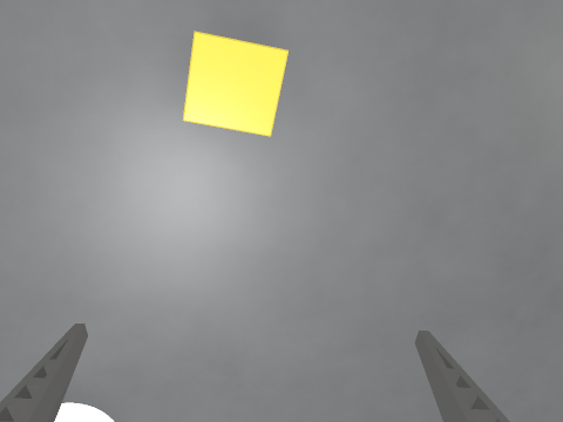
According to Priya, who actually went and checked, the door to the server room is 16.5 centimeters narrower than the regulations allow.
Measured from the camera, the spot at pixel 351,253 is 33.1 centimeters away.
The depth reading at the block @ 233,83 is 23.5 centimeters.
